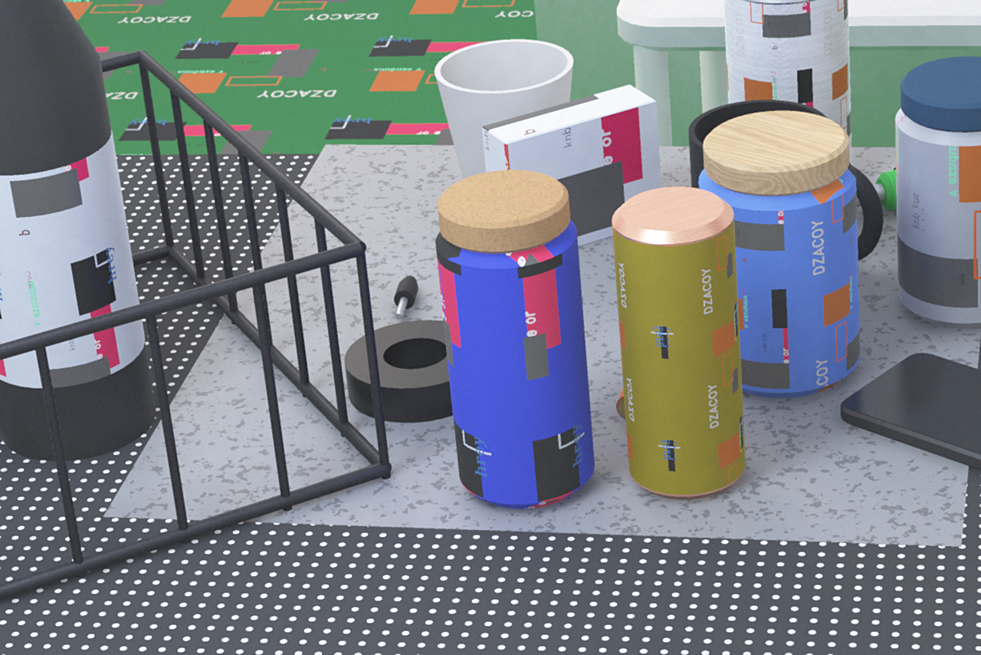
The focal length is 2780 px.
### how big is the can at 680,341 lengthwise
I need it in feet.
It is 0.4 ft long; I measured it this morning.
0.4 ft

